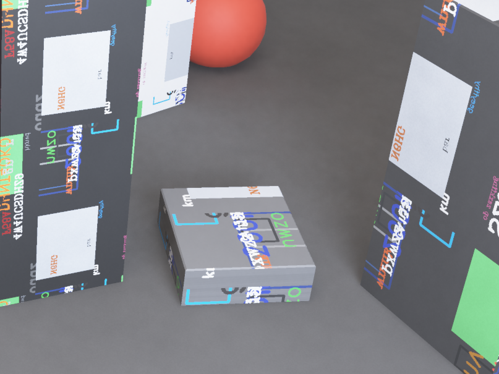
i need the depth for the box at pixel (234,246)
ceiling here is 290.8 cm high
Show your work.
Physical size: about 7.8 cm
Edge pixels: (164, 247), (304, 242)
Size in the image = sqrt((304 - 164)^2 + (247 - 242)^2) = 140 px
Focal length: about 1100 px
Distance = focal length * physical size / size in the image = 1100 * 7.8 / 140 = 61.3 cm
